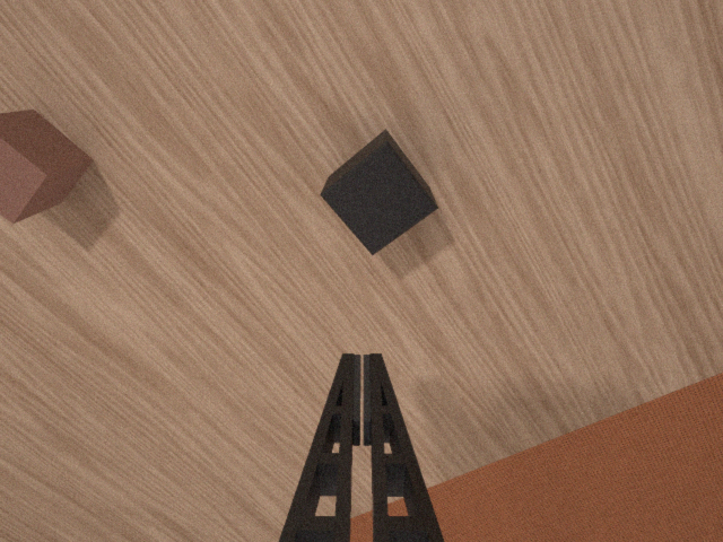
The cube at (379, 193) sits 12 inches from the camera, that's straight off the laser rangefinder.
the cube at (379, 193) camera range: 12 inches
